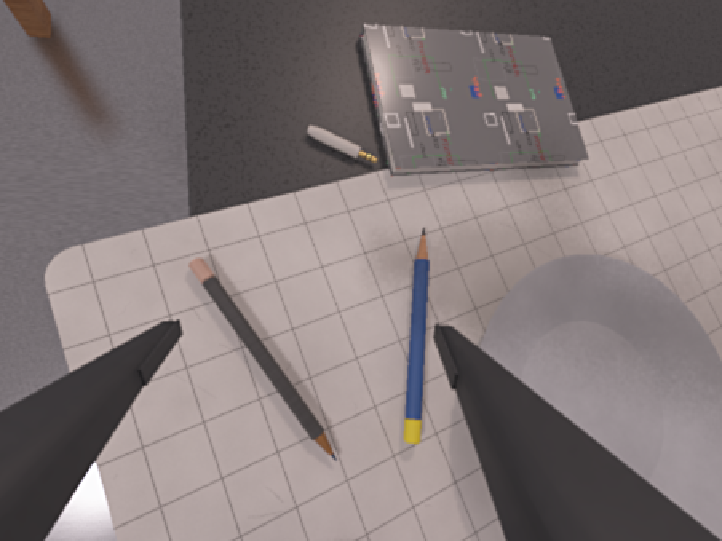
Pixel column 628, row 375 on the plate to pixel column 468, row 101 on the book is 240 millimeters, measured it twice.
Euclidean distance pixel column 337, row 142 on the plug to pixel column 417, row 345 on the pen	146 millimeters
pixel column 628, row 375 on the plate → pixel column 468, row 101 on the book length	240 millimeters
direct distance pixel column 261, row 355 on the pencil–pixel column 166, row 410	57 millimeters
